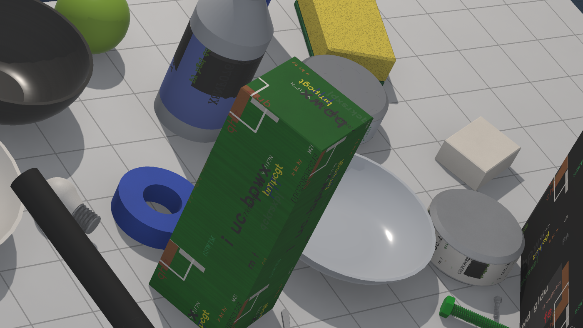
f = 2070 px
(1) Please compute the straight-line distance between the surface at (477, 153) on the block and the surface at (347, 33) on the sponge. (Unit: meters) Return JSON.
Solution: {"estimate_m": 0.16}
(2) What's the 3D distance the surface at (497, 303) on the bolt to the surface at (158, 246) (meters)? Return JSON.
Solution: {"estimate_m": 0.29}
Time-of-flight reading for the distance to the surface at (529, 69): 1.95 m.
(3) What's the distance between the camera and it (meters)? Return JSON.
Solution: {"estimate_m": 1.95}
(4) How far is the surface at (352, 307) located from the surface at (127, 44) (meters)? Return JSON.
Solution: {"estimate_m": 0.32}
